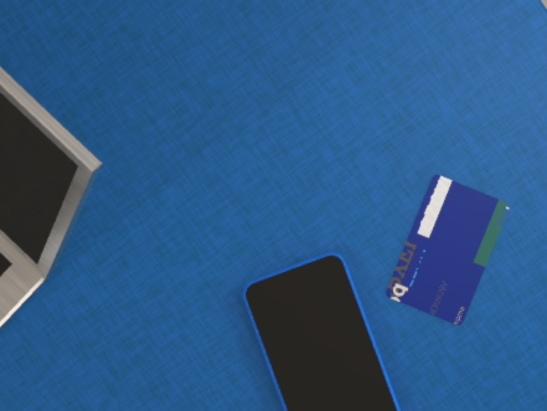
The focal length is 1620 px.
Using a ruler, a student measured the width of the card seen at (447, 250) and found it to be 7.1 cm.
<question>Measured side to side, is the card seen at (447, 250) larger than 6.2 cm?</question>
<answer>yes</answer>
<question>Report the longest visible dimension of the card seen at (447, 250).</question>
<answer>roughly 11.4 cm</answer>
